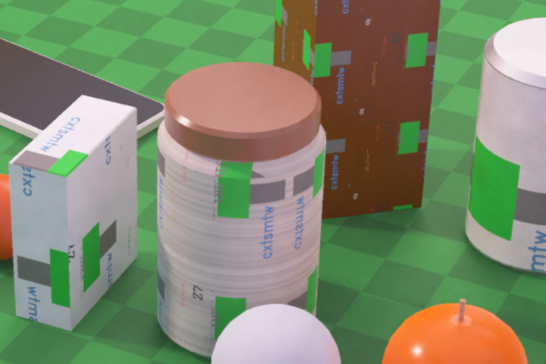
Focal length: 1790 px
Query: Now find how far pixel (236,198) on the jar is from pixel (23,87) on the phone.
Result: It comes to 11.7 inches.
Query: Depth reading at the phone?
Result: Somewhere near 41 inches.
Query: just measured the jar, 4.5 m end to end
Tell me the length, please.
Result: About 4.5 inches, going by the photo. Is 4.5 m a typo?
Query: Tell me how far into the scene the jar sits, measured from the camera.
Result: Close to 30.6 inches.
